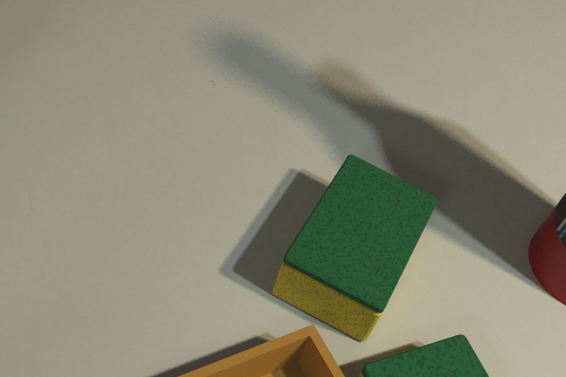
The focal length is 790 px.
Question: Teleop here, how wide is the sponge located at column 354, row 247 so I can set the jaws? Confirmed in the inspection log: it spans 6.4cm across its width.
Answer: 6.4cm.

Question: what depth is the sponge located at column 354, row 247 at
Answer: About 46.8cm.

